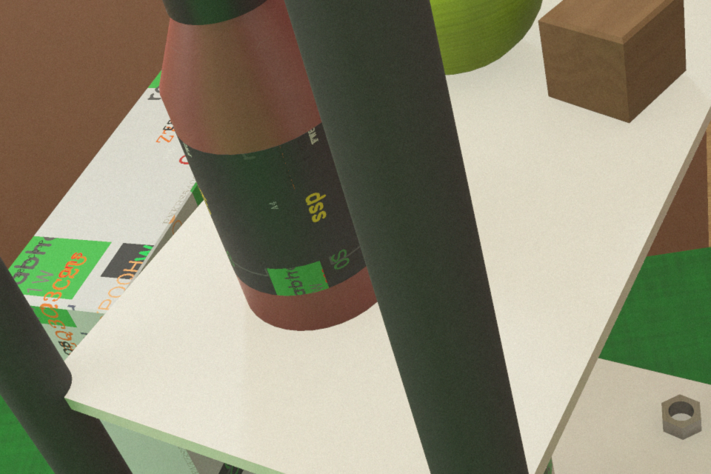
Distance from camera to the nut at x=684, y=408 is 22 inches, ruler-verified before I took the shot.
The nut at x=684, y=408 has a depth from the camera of 22 inches.
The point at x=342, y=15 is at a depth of 6 inches.
